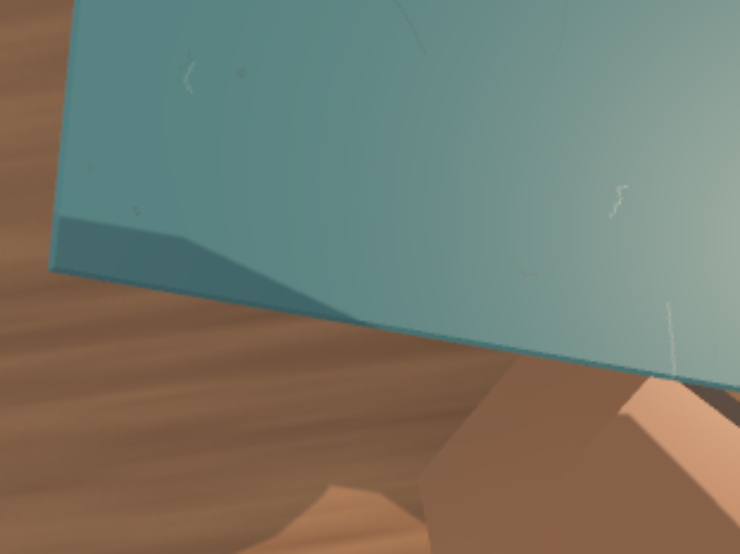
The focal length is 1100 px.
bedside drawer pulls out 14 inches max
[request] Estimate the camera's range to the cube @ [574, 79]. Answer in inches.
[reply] 2.8
